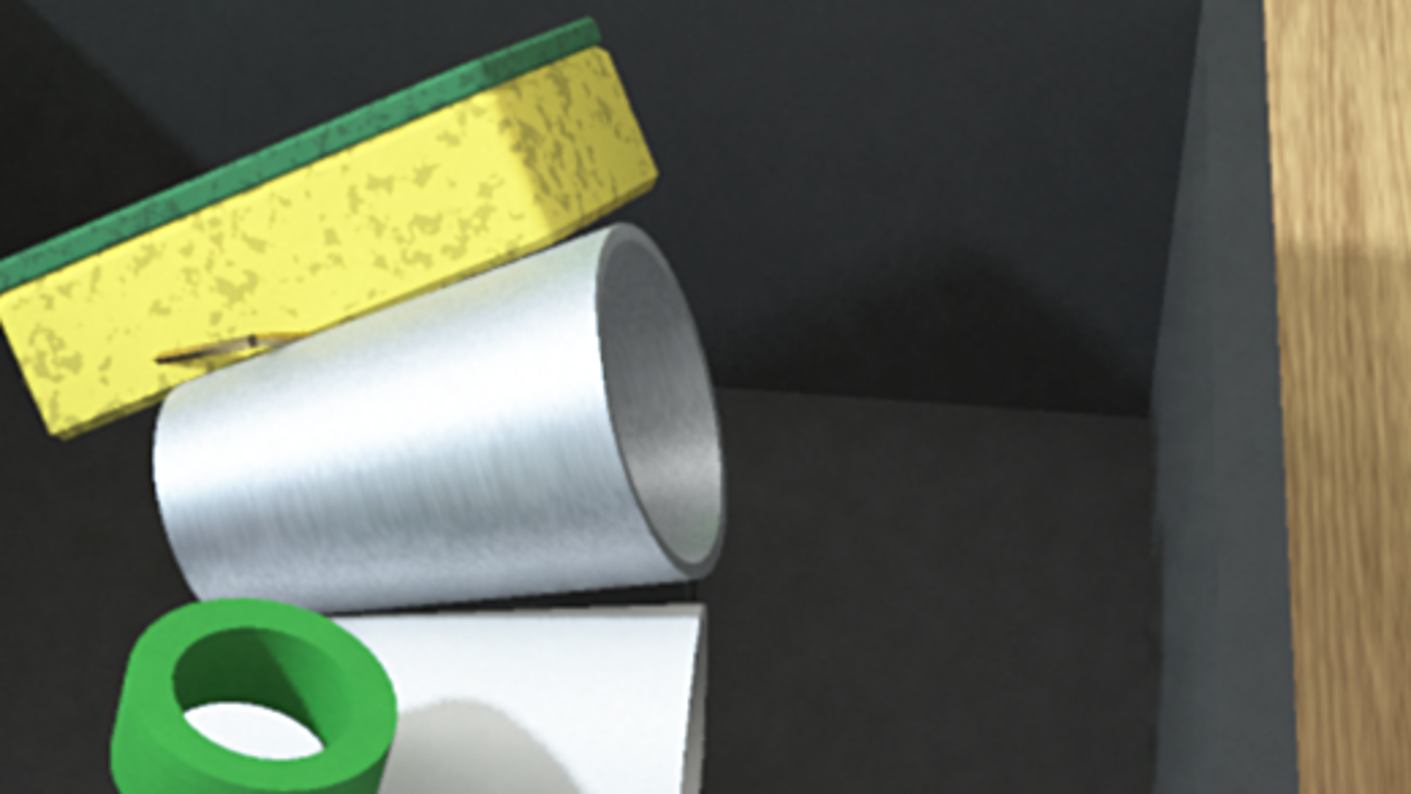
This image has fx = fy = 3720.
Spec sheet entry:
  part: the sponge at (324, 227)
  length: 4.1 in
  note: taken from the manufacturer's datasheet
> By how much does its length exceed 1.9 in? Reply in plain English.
That would be 2.2 in.
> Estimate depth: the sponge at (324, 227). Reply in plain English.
That's 22.1 in.
